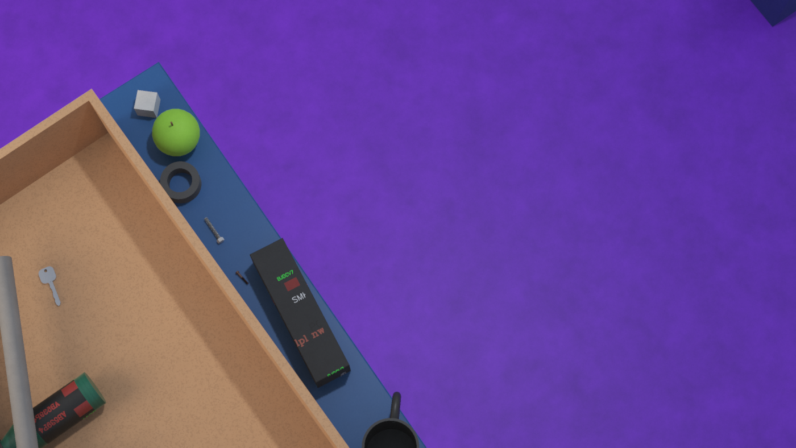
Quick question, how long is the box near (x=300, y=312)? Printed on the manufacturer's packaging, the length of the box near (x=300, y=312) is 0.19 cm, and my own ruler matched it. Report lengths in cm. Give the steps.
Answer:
0.19 cm can't be right, so I'll go by the picture.
Distance from the camera ≈ 173.0 cm
Edge pixels: (266, 246), (334, 378)
Size in the image = √((334 - 266)² + (378 - 246)²) = 148 px
Focal length ≈ 1410 px
Actual size = distance from the camera · size in the image / focal length = 173.0 · 148 / 1410 = 18.2 cm
